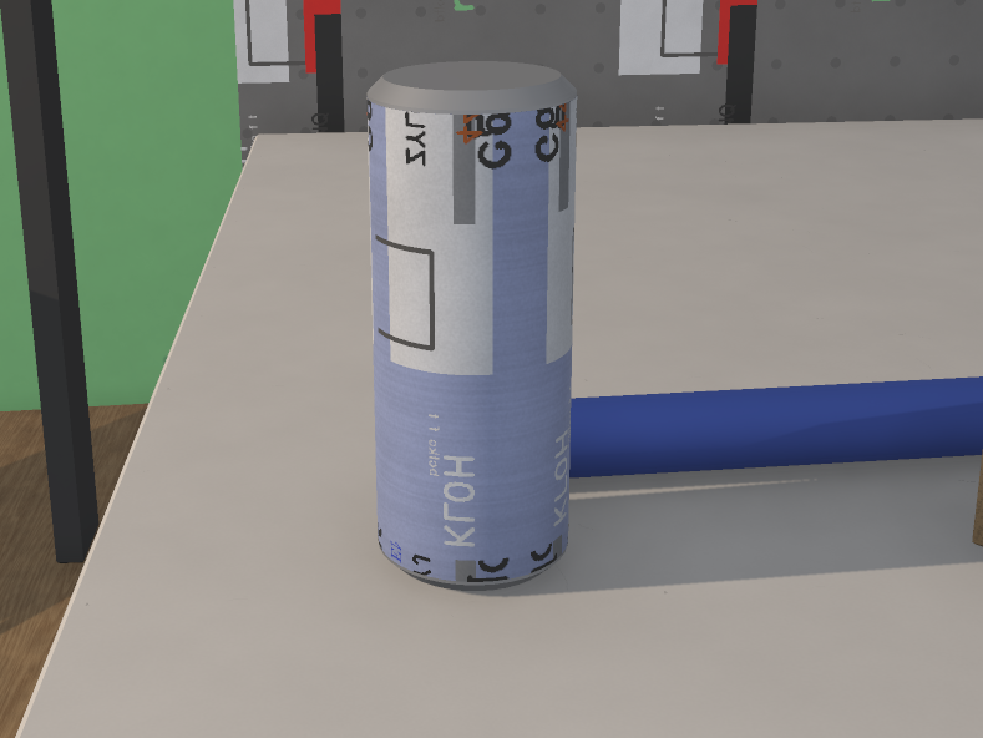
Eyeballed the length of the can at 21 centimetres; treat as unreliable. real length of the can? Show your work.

Depth ≈ 37.4 cm
Edge pixels: (471, 61), (471, 590)
Size in pixels = 590 - 61 = 529 px
Focal length ≈ 1440 px
True size = depth · size in pixels / focal length = 37.4 · 529 / 1440 = 13.7 cm
